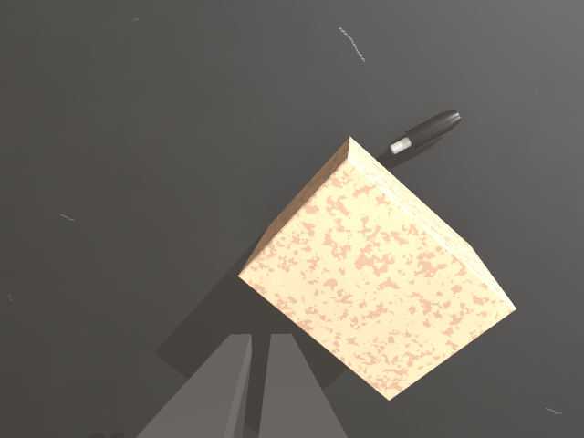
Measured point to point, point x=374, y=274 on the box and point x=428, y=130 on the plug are 87 mm apart.
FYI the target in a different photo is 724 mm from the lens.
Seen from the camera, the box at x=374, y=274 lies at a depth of 168 mm.
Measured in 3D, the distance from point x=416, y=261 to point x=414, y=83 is 103 mm.
